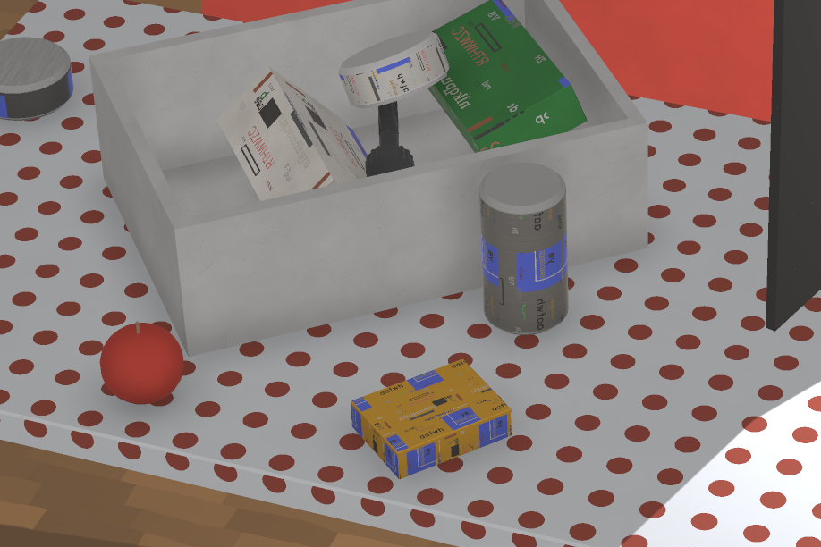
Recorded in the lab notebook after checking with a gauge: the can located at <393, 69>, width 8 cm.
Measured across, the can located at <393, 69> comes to 8 cm.
